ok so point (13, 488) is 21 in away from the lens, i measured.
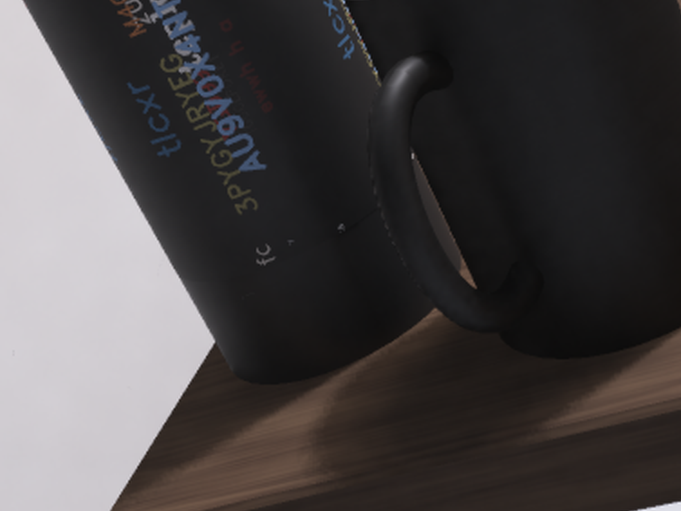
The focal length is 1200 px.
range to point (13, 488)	21 in
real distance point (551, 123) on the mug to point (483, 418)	3.2 in
